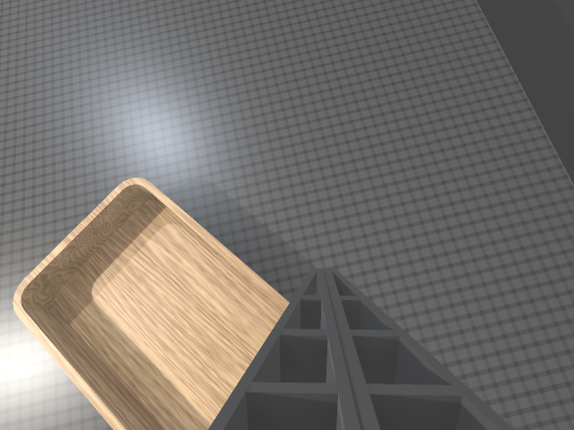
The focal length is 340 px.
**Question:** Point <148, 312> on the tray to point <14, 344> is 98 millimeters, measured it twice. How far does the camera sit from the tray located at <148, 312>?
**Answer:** The depth is 232 millimeters.

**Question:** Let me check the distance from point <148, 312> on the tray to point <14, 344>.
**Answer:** You said it's 98 millimeters.

